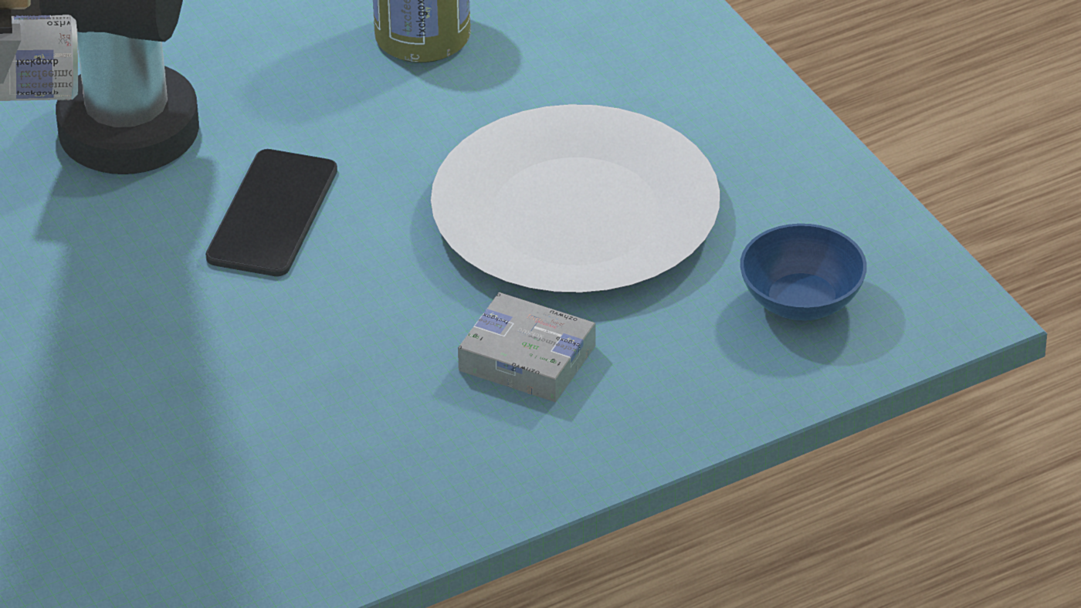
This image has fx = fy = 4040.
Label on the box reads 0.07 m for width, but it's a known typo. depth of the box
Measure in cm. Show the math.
Physical span ≈ 9.5 cm
Endpoints: (472, 329), (581, 364)
Span in the image = sqrt((581 - 472)^2 + (364 - 329)^2) = 114 px
Distance = focal length * physical span / span in the image = 4040 * 9.5 / 114 = 336.7 cm
